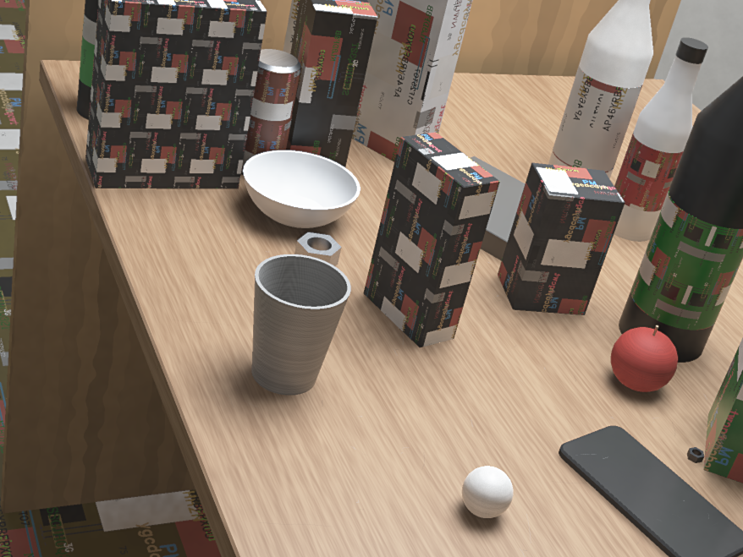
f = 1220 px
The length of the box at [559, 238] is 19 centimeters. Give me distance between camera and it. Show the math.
Actual size ≈ 19.0 cm (given)
Opposite edges: (539, 311), (582, 168)
Size in the image = √((582 - 539)² + (311 - 168)²) = 149 px
Depth = focal length × actual size / size in the image = 1220 × 19.0 / 149 = 155.6 cm
